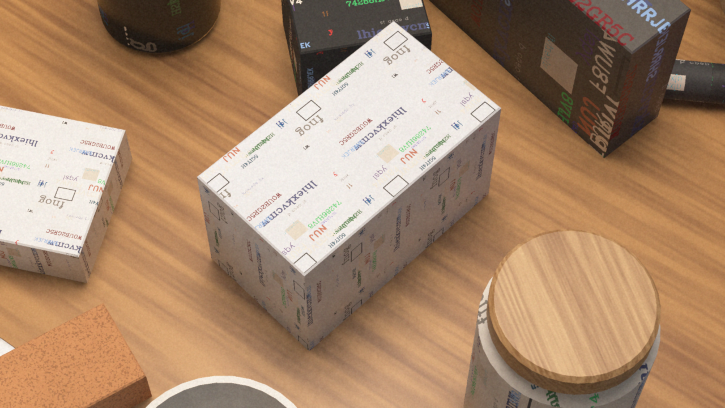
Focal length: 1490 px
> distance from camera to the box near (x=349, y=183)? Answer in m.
About 0.669 m.
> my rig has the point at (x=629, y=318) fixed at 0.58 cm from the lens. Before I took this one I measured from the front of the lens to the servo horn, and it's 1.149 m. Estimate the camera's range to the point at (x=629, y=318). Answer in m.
It looks closer to 0.585 m, so I'd double-check that 0.58 cm.
